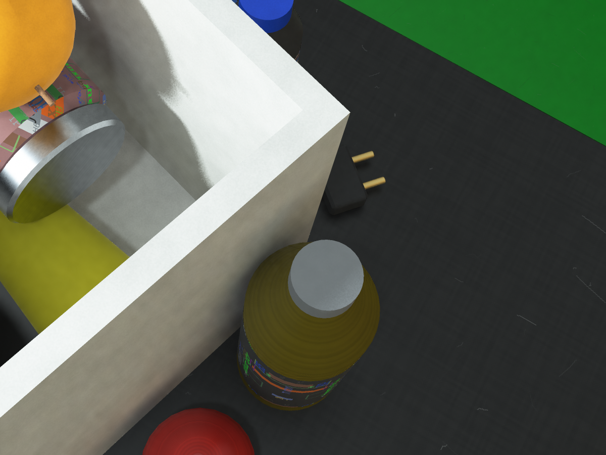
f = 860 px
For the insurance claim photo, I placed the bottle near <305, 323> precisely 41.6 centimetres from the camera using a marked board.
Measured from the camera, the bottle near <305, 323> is 41.6 centimetres away.
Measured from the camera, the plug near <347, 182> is 61.1 centimetres away.
